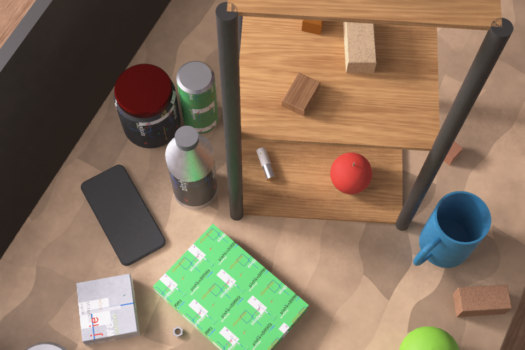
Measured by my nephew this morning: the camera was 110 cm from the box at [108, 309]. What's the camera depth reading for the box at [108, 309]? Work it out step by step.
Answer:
Depth = 110.0 cm (your figure)
Answer: 110.0 cm
